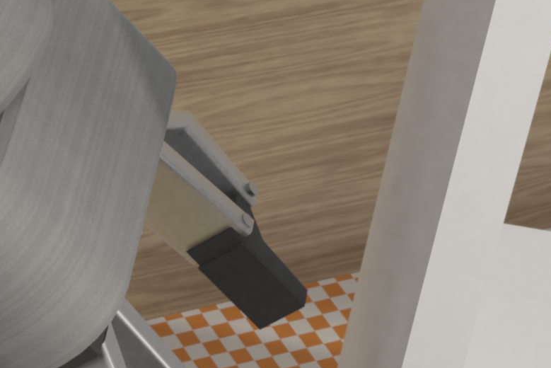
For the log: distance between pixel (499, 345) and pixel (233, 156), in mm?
358 mm.
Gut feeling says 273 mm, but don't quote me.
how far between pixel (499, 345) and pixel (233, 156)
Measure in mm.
358 mm.
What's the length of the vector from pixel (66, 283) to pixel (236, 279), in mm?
121 mm.
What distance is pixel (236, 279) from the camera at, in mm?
741 mm.
